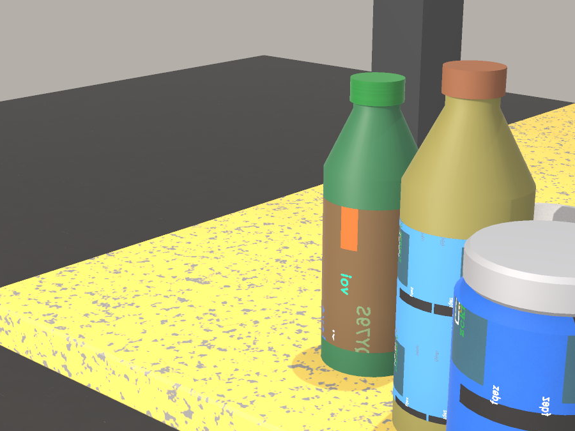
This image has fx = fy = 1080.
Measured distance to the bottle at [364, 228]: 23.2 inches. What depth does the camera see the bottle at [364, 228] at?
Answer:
23.2 inches
